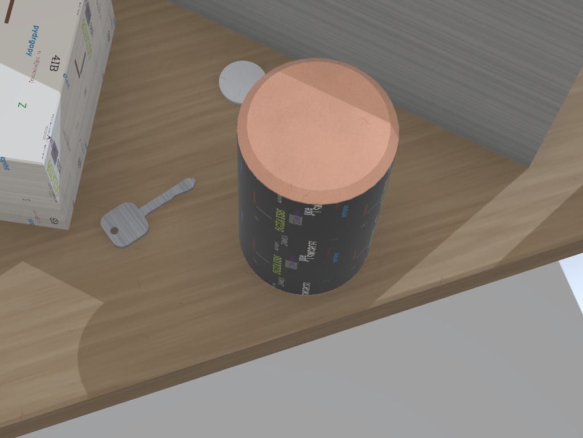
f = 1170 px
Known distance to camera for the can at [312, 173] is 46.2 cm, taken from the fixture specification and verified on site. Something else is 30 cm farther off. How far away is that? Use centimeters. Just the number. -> 76.2
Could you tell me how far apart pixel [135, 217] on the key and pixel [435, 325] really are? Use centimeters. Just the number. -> 77.4
